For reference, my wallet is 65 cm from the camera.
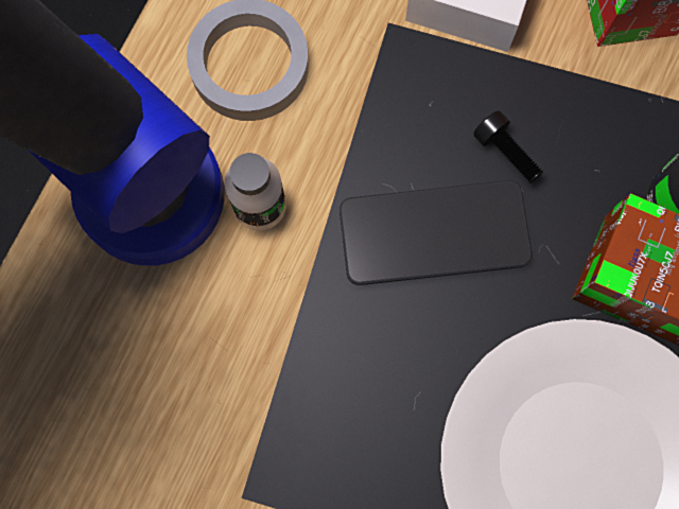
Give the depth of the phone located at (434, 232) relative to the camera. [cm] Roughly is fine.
Approximately 78 cm
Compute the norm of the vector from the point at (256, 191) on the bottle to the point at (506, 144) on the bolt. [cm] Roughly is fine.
Approximately 22 cm
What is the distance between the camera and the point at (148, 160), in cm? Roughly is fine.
Approximately 60 cm
